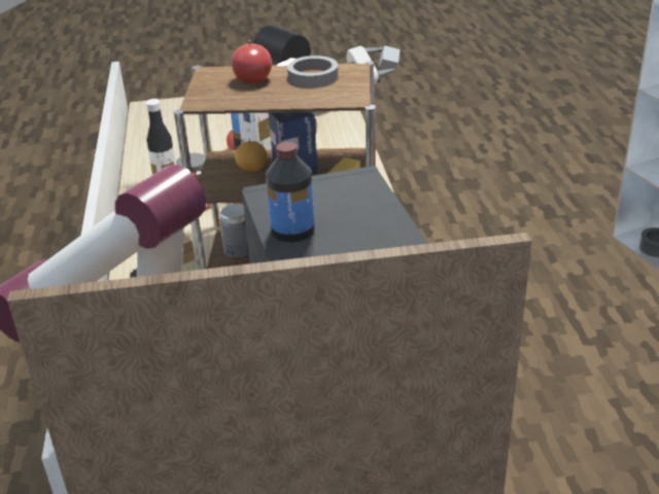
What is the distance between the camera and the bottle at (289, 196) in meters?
1.29 m

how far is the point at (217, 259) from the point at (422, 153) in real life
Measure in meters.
1.84 m

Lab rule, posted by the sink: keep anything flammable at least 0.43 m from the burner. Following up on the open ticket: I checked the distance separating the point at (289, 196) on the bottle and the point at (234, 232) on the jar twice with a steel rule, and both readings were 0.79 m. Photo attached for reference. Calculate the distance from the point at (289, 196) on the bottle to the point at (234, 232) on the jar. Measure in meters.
0.79 m

